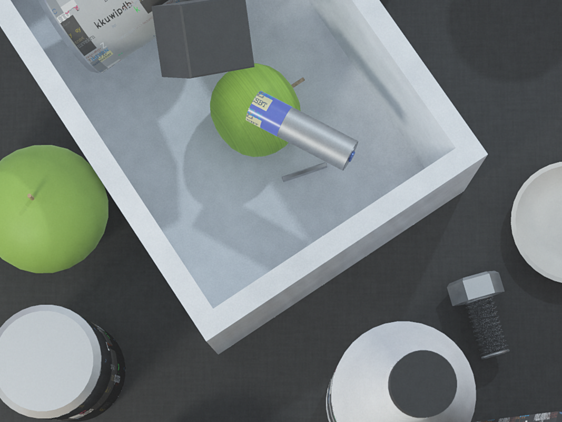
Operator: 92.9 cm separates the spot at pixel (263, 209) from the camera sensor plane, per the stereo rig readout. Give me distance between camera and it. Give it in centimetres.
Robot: The camera is 92.9 cm from the spot at pixel (263, 209).
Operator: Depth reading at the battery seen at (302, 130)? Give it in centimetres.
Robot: Depth: 85.3 cm.
